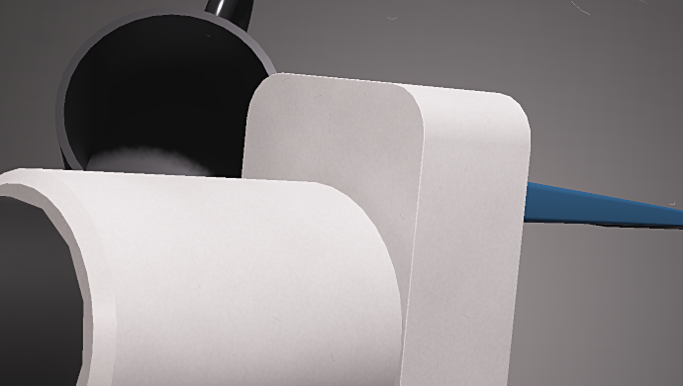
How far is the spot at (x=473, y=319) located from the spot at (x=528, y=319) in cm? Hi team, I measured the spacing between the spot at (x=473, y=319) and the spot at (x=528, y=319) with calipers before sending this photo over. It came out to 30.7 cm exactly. 30.7 cm
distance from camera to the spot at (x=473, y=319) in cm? 41.1 cm
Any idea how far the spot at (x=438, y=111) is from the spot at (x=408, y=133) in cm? 0.7 cm
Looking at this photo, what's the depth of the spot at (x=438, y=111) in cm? 40.1 cm
